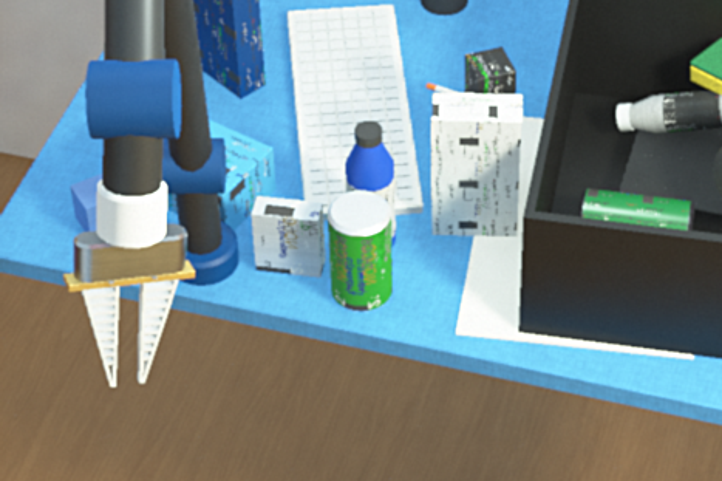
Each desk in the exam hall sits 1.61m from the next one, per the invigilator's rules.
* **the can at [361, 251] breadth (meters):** 0.06
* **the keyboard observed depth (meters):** 2.46
